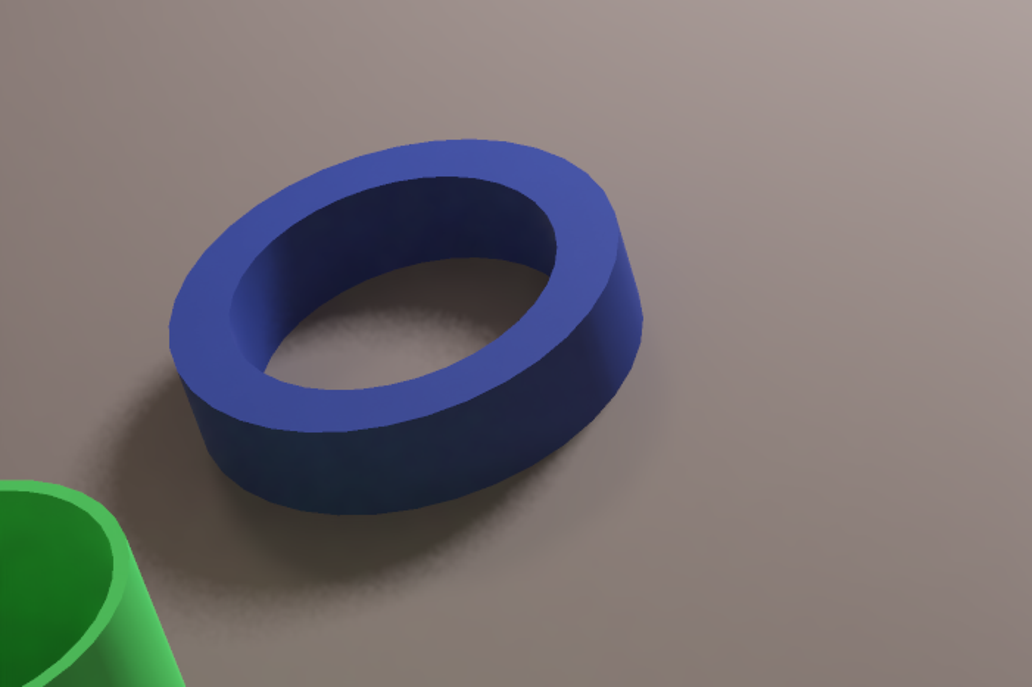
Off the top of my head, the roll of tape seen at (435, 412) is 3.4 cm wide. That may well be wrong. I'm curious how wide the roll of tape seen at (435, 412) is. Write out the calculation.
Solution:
Distance from the camera: about 98.0 cm
Edges: (191, 406), (624, 248)
Apparent size = sqrt((624 - 191)^2 + (406 - 248)^2) = 461 px
Focal length: about 4430 px
Real size = distance from the camera * apparent size / focal length = 98.0 * 461 / 4430 = 10.2 cm
